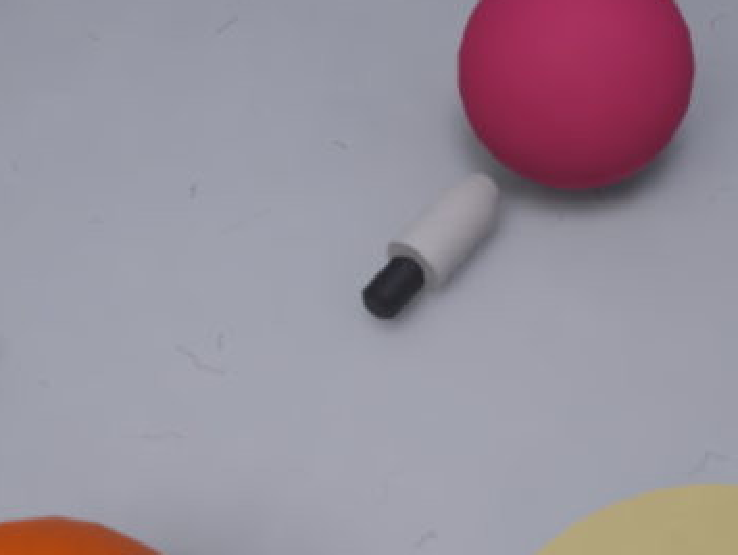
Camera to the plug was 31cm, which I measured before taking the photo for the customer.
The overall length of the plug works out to 5.6cm.
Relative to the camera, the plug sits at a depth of 31cm.
